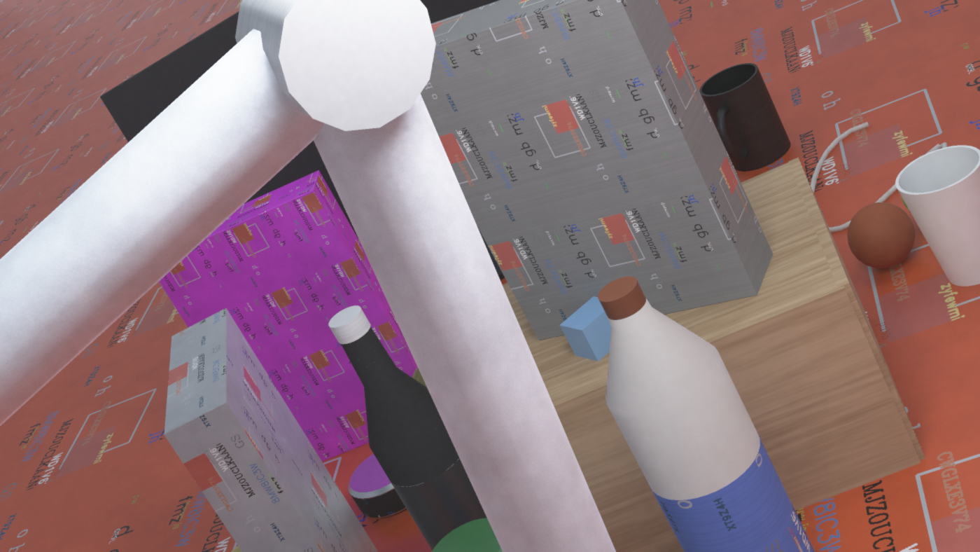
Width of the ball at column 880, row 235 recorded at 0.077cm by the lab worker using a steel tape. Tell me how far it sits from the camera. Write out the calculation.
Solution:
0.077cm can't be right, so I'll go by the picture.
Actual size ≈ 6.4 cm
Opposite edges: (847, 235), (915, 235)
Size in pixels = 915 − 847 = 68 px
Focal length ≈ 1650 px
Depth = focal length × actual size / size in pixels = 1650 × 6.4 / 68 = 155.3 cm
